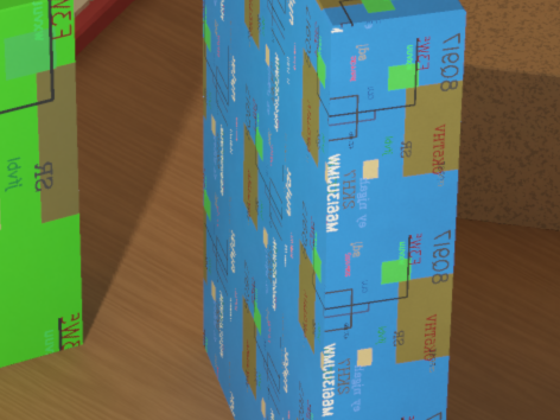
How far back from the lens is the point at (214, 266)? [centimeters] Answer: 143 cm from the camera.
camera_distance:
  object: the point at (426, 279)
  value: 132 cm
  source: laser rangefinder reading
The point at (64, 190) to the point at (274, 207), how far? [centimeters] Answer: I get 17 cm.
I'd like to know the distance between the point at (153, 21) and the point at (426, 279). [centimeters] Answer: Straight line: 54 cm.
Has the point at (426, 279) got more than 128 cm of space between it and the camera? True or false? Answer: True.
